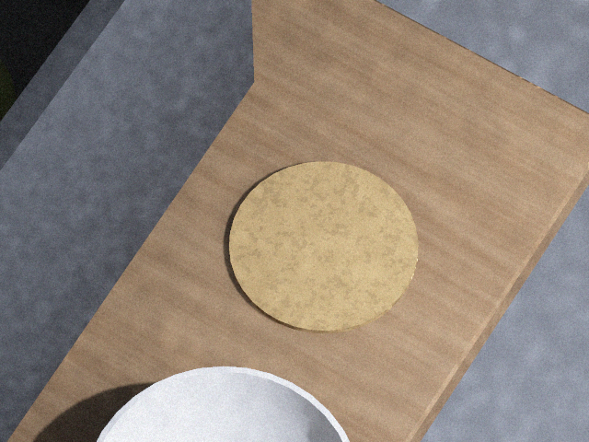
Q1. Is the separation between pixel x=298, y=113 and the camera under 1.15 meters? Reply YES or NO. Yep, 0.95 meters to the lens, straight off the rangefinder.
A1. YES

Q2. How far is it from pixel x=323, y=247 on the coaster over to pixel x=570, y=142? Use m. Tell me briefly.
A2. Taking depth into account, pixel x=323, y=247 on the coaster and pixel x=570, y=142 are 0.11 meters apart.

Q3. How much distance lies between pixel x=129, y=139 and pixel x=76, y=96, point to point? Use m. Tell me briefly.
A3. The Euclidean distance from pixel x=129, y=139 to pixel x=76, y=96 measures 0.07 meters.

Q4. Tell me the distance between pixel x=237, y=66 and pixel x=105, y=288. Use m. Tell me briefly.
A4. Measured in 3D, the distance from pixel x=237, y=66 to pixel x=105, y=288 is 0.1 meters.

